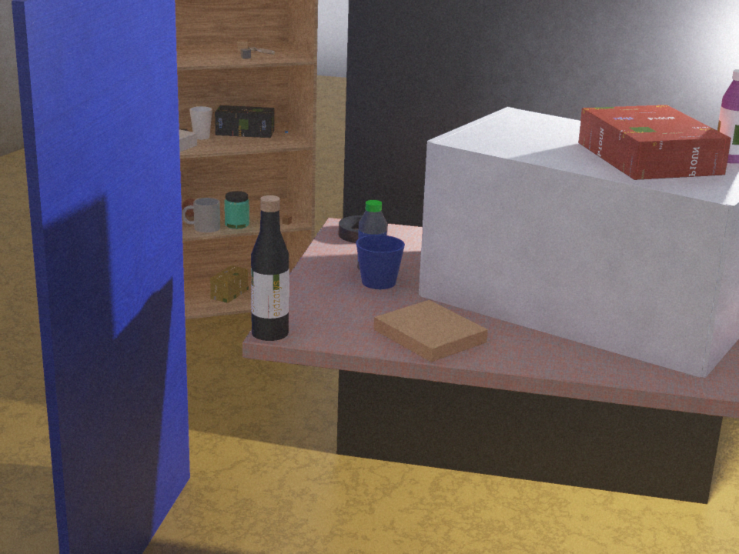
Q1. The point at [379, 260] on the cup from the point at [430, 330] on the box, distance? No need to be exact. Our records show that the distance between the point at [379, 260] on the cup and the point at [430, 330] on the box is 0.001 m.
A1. Roughly 0.2 m. The 0.001 m figure must have the wrong number or unit.

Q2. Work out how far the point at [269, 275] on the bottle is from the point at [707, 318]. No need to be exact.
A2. 0.7 m

